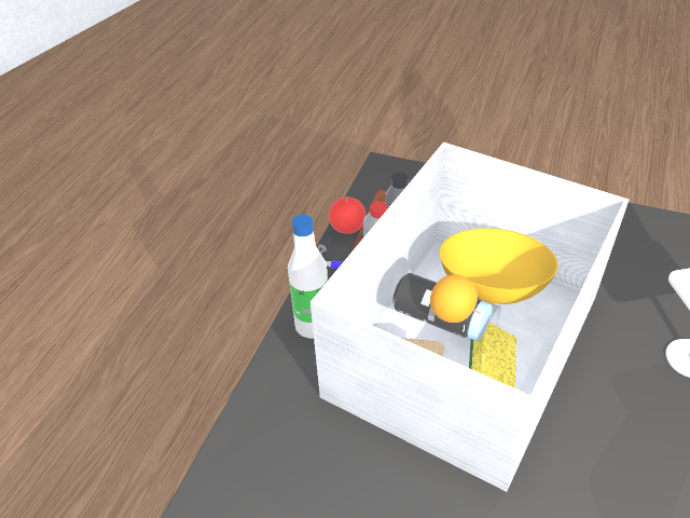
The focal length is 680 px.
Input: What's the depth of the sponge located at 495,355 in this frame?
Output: 98.3 cm.
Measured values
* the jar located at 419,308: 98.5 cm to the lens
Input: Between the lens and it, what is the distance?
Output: 98.5 cm.
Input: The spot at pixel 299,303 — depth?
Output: 105.8 cm.
